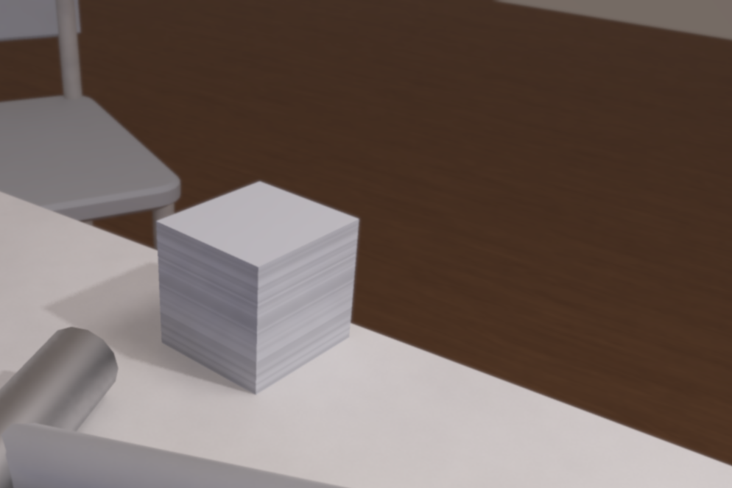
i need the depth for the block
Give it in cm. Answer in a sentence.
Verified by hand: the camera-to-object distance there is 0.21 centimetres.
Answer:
That 0.21 centimetres doesn't fit this picture. I'd estimate 29.4 centimetres.
